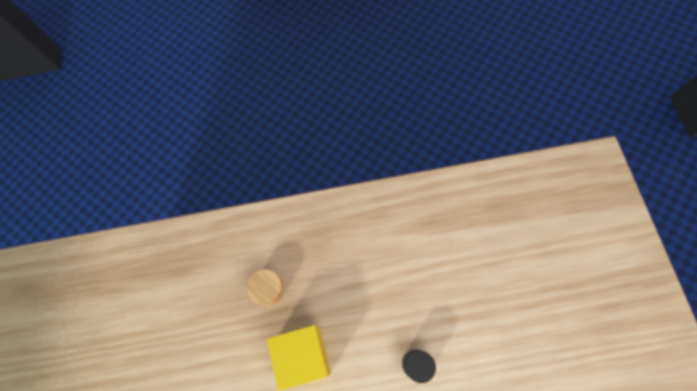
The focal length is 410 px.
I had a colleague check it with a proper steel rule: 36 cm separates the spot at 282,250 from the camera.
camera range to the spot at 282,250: 36 cm.
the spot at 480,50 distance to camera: 114 cm.
